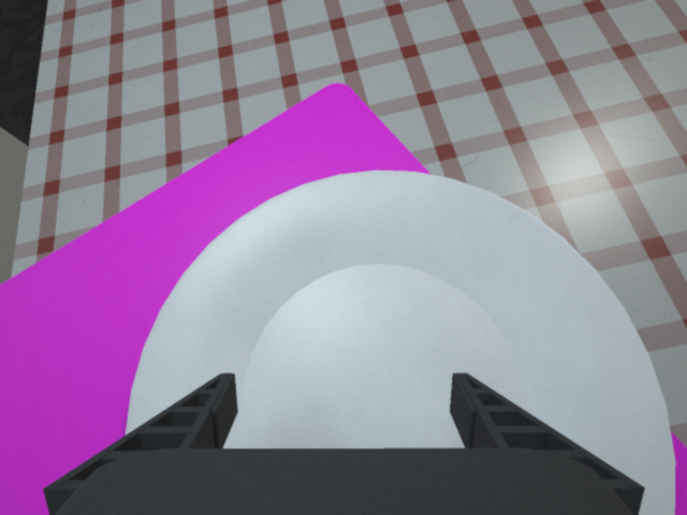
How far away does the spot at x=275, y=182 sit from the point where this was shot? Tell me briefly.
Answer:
The camera is separated from the spot at x=275, y=182 by 25 centimetres.
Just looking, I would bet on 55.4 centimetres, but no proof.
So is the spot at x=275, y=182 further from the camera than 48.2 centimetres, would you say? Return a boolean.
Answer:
false
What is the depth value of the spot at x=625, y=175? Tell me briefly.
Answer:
The camera is separated from the spot at x=625, y=175 by 22.6 centimetres.
